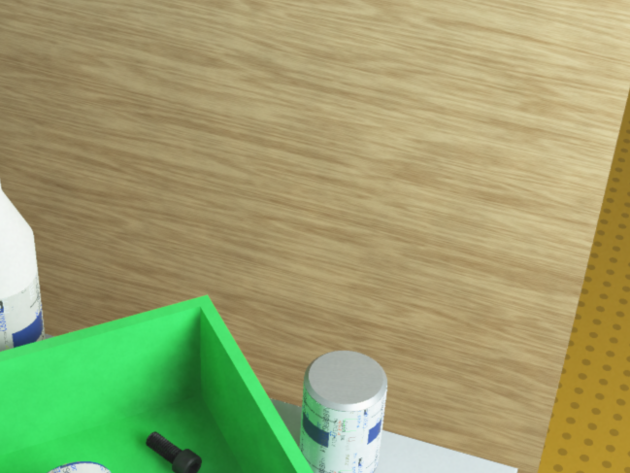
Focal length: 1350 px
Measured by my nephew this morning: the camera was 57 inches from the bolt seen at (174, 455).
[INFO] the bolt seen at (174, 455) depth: 57 inches
